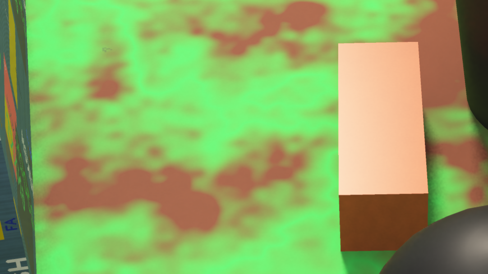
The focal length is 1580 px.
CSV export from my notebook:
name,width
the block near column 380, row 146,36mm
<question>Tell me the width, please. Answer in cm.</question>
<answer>Based on your figure, 3.6 cm.</answer>
